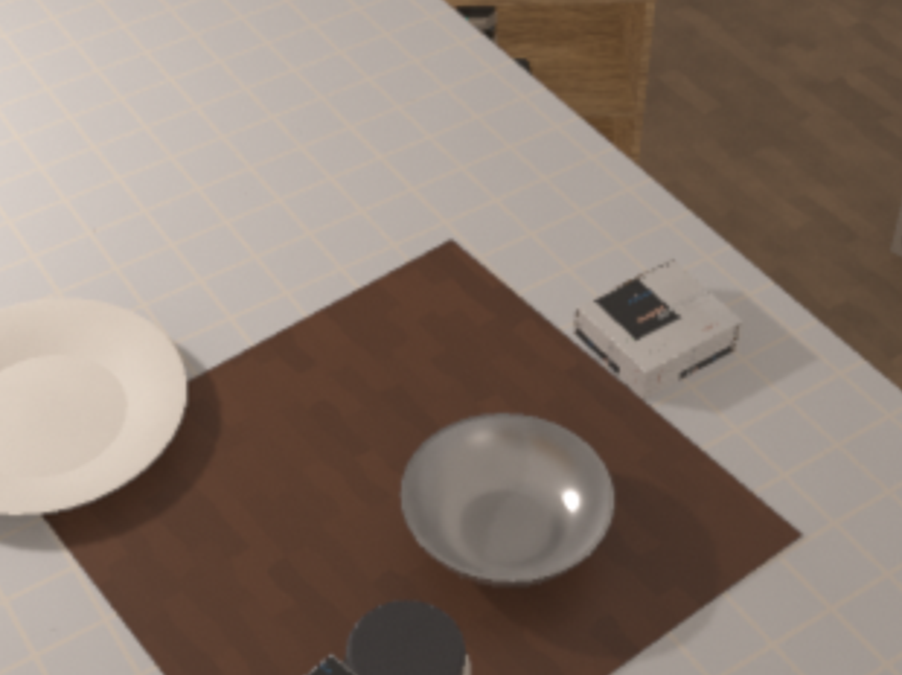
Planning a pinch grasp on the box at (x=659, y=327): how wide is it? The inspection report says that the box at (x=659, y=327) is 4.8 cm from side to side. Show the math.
True span ≈ 4.8 cm (your figure)
Answer: 4.8 cm
